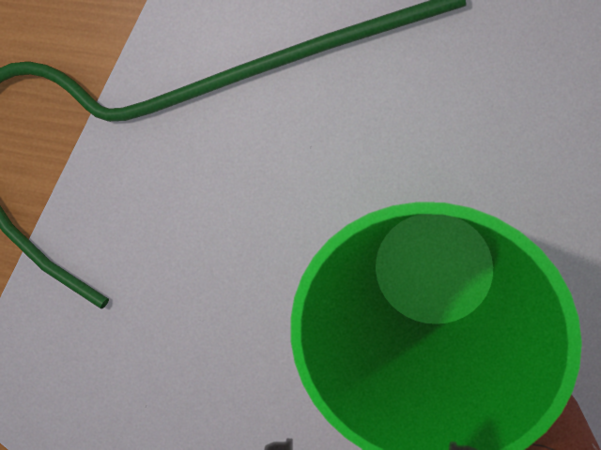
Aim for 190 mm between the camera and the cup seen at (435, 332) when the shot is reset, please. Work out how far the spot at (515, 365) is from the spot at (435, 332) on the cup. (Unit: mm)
52 mm
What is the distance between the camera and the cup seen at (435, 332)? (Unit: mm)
217 mm
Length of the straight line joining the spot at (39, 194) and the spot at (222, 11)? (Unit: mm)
127 mm
